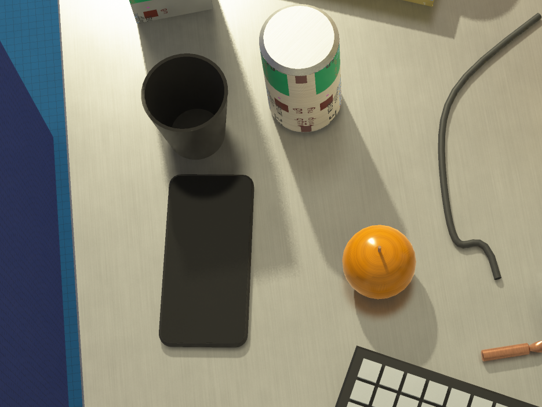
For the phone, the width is 74 mm.
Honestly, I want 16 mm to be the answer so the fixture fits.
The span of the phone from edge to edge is 74 mm.
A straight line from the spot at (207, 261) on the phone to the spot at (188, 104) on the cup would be 148 mm long.
